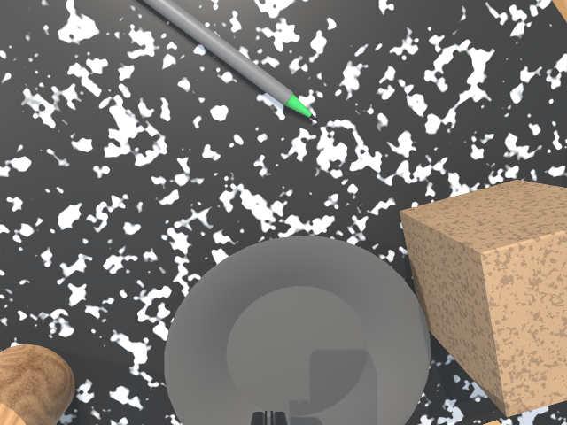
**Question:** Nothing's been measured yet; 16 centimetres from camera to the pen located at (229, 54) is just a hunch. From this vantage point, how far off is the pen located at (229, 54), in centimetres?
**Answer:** About 20 centimetres

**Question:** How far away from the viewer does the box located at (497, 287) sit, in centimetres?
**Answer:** About 15 centimetres

